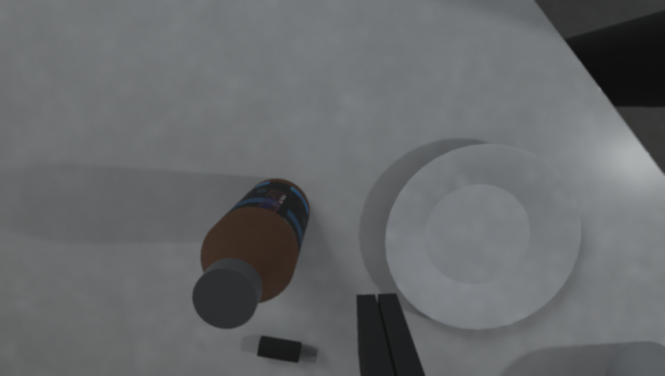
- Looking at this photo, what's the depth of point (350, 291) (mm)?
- 365 mm
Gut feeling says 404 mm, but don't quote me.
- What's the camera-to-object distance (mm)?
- 365 mm
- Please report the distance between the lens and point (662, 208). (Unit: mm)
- 345 mm
